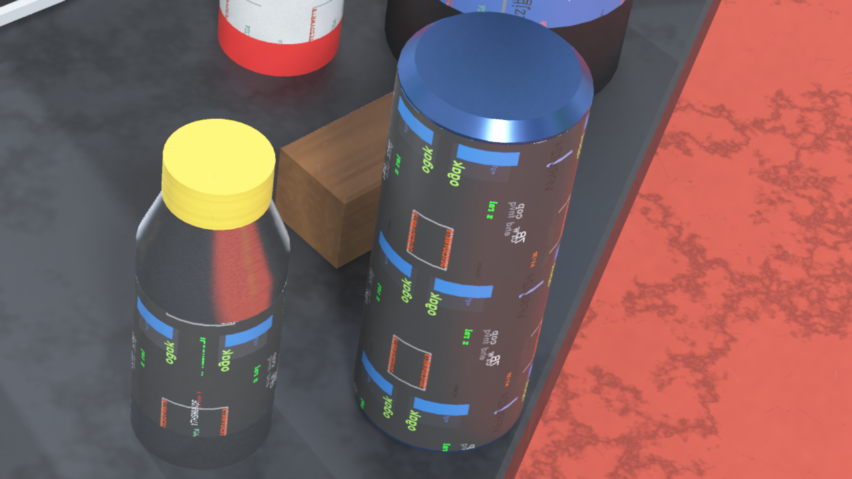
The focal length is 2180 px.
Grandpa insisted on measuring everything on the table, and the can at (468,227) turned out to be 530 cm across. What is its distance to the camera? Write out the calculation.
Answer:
530 cm can't be right, so I'll go by the picture.
Actual size: about 5.2 cm
Endpoints: (377, 213), (557, 251)
Apparent size = sqrt((557 - 377)^2 + (251 - 213)^2) = 184 px
Distance from the camera = focal length * actual size / apparent size = 2180 * 5.2 / 184 = 61.6 cm
